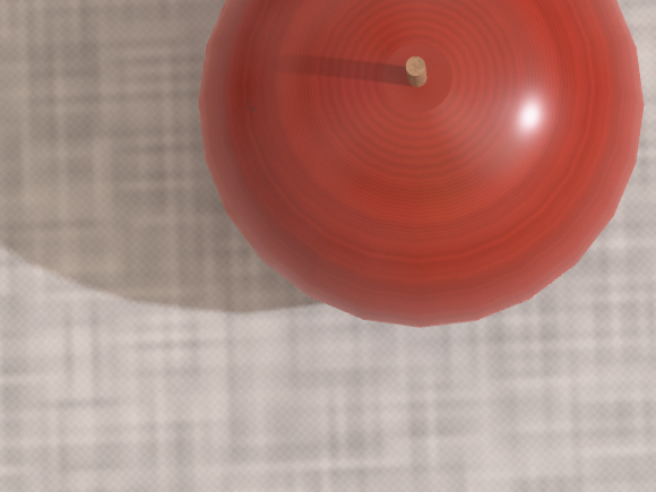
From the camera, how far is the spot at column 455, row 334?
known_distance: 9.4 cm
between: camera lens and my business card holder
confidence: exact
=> The distance between the lens and the spot at column 455, row 334 is 33.5 cm.
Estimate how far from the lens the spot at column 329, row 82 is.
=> In camera coordinates, the spot at column 329, row 82 has a depth of 28.1 cm.
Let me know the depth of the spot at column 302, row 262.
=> The camera sees the spot at column 302, row 262 at a depth of 29.4 cm.
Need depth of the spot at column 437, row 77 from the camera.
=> Relative to the camera, the spot at column 437, row 77 sits at a depth of 27.9 cm.
